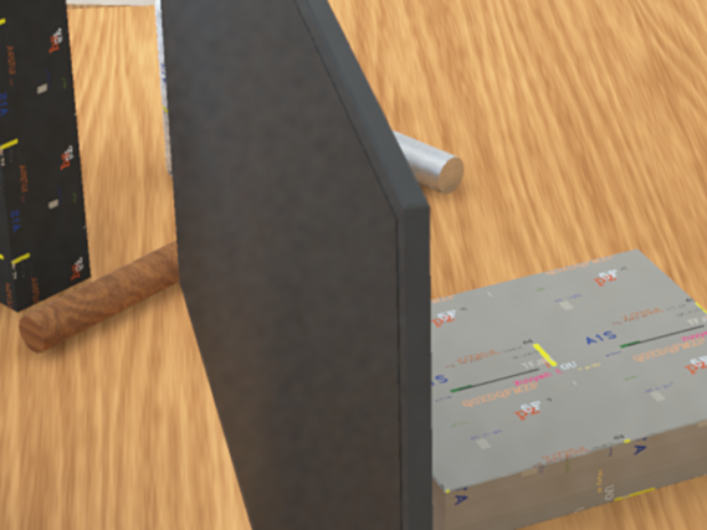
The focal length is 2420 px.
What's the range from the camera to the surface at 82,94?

1814 millimetres.

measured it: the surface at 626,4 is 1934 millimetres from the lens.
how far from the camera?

1934 millimetres.

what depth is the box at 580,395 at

1375 millimetres.

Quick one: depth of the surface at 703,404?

1365 millimetres.

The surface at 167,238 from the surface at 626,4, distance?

502 millimetres.

